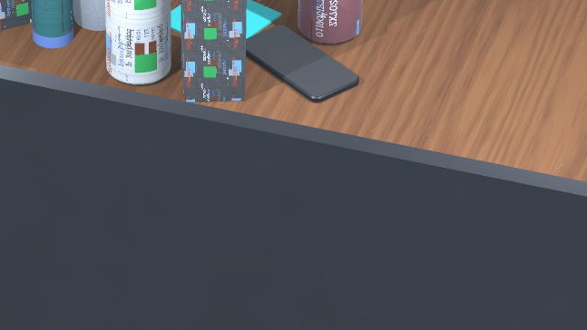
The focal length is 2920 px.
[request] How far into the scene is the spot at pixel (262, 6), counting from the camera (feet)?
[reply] About 11 feet.
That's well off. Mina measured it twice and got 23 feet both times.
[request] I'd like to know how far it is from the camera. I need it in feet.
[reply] 23 feet.
